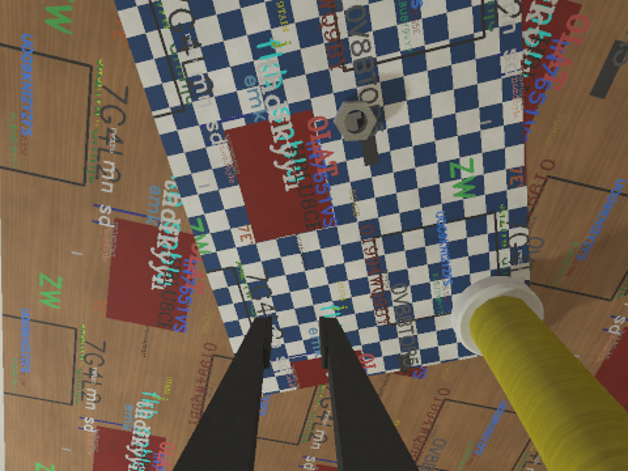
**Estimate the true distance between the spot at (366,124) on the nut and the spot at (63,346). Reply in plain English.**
About 16 inches.

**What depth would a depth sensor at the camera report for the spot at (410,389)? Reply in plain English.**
That's 20.6 inches.

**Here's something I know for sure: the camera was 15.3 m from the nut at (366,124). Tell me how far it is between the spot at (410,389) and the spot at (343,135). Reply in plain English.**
Estimated: 12.3 inches.

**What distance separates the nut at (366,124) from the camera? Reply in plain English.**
That 15.3 m doesn't fit this picture. I'd estimate 15.3 inches.

